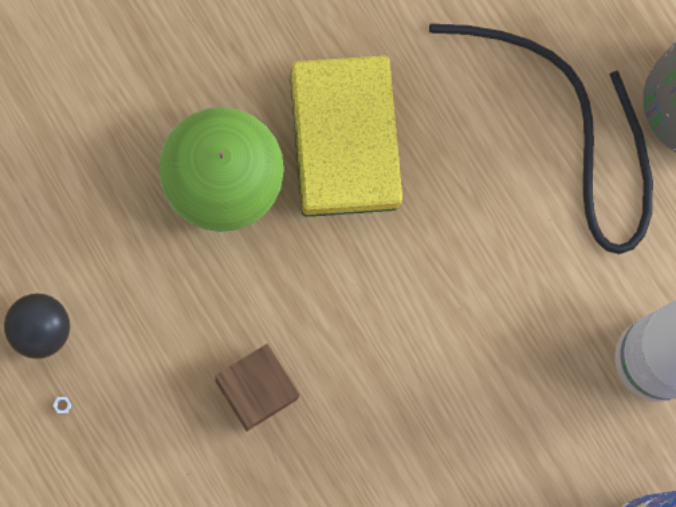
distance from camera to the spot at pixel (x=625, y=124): 1.145m
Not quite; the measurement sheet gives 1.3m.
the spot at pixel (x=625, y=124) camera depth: 1.3m
